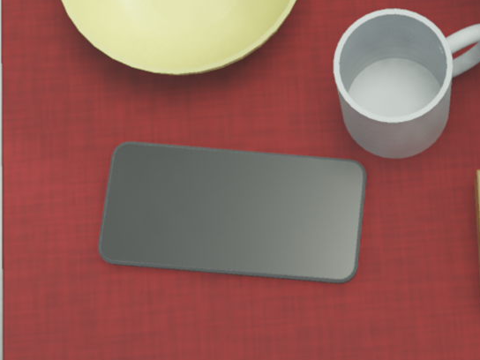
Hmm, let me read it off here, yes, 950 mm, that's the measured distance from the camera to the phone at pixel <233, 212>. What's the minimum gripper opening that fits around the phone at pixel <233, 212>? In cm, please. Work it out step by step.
Distance from the camera ≈ 95.0 cm (given)
Endpoints: (227, 273), (237, 150)
Span in the image = √((237 − 227)² + (273 − 150)²) = 123 px
Focal length ≈ 1330 px
Real span = distance from the camera × span in the image / focal length = 95.0 × 123 / 1330 = 8.8 cm
